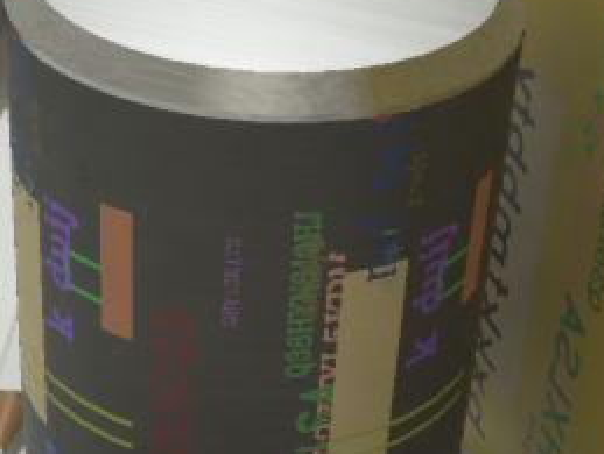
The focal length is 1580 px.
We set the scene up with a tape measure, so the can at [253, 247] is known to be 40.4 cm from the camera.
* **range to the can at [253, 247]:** 40.4 cm.
